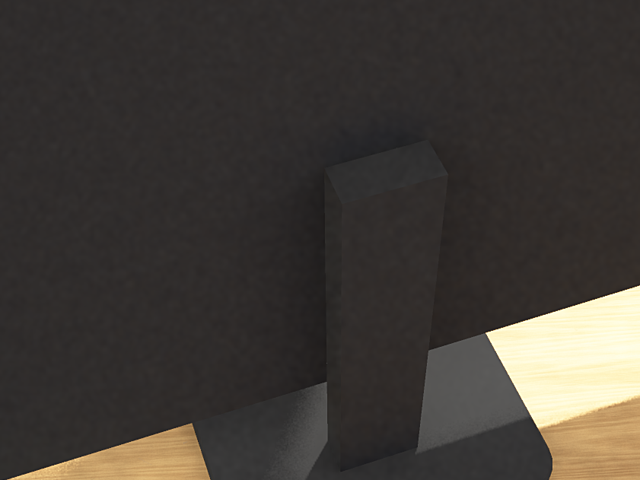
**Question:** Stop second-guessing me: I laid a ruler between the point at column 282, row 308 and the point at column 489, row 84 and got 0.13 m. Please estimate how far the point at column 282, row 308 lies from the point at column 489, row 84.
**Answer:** You said it's 0.13 m.

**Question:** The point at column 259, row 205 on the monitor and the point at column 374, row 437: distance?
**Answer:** I get 0.172 m.

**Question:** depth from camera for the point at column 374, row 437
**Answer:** 0.551 m from the camera.

